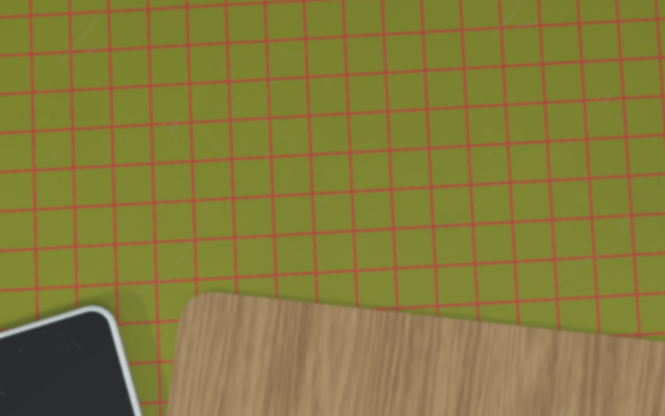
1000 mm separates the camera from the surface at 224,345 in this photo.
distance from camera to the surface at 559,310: 991 mm
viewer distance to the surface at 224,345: 1000 mm
